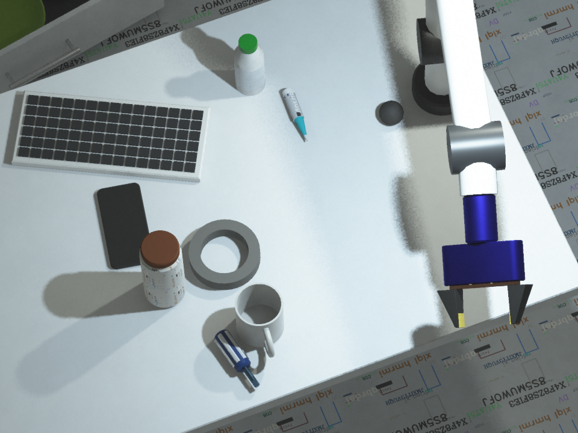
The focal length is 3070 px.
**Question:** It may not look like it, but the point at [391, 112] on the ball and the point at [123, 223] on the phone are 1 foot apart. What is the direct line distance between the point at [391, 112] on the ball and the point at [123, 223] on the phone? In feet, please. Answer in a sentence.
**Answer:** Measured in 3D, the distance from the point at [391, 112] on the ball to the point at [123, 223] on the phone is 1 foot.

